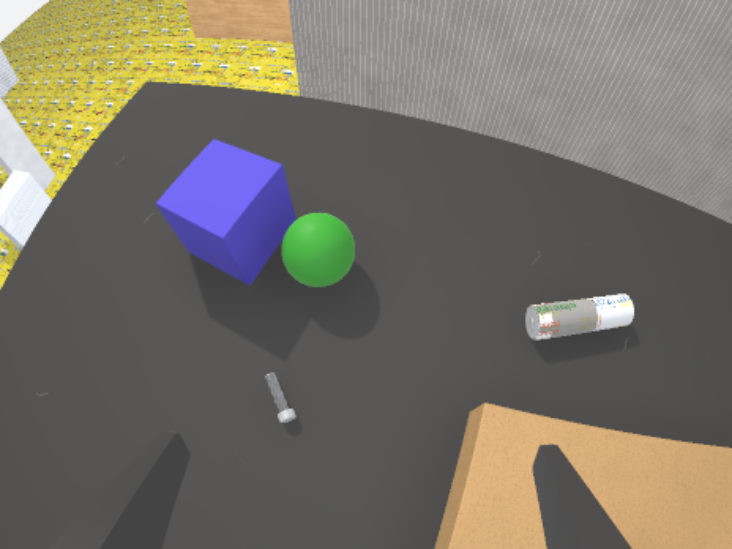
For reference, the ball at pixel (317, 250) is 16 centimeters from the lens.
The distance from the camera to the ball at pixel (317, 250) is 16 centimeters.
